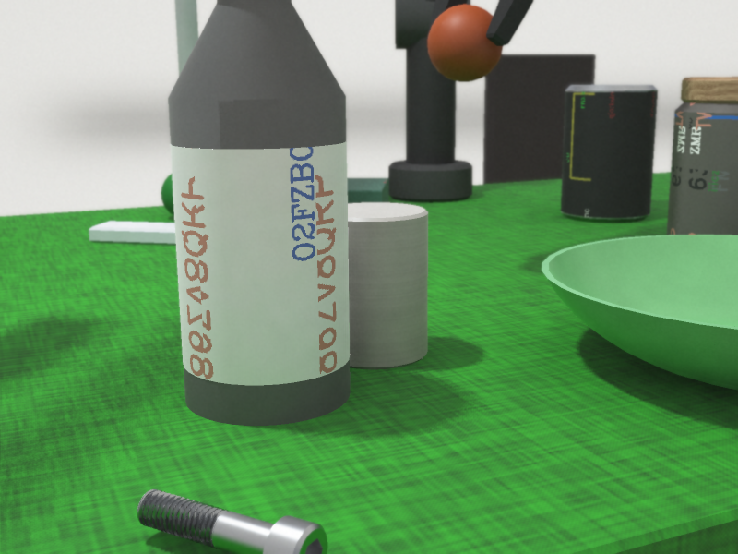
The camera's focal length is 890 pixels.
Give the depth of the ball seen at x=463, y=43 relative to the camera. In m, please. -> 0.484 m
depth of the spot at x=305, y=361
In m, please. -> 0.311 m
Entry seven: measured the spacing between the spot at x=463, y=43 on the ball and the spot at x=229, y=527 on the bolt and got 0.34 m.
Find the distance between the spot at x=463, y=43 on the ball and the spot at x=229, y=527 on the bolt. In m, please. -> 0.34 m
